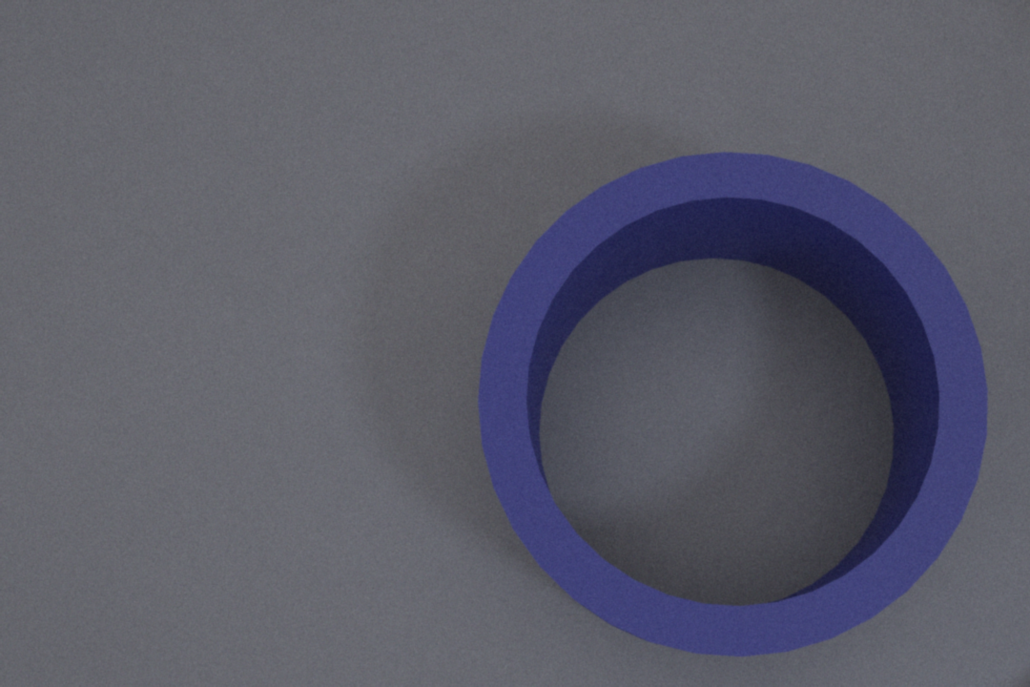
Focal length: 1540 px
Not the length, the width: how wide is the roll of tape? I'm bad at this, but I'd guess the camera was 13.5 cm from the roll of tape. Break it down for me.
Depth ≈ 28.3 cm
Endpoints: (508, 519), (956, 289)
Span in pixels = √((956 − 508)² + (519 − 289)²) = 504 px
Real span = depth × span in pixels / focal length = 28.3 × 504 / 1540 = 9.3 cm
